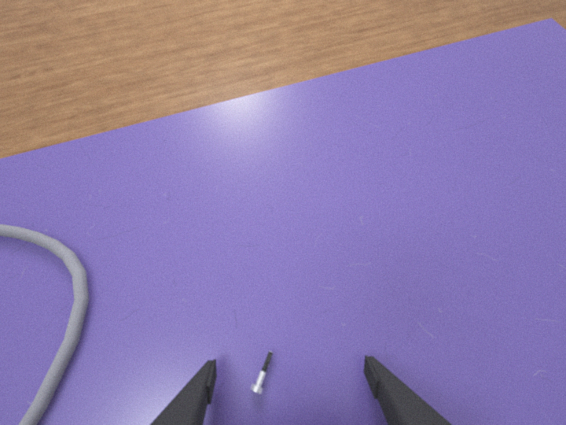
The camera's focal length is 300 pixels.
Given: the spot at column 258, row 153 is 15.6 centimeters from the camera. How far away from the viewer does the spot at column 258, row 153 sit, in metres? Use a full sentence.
Relative to the camera, the spot at column 258, row 153 sits at a depth of 0.156 m.
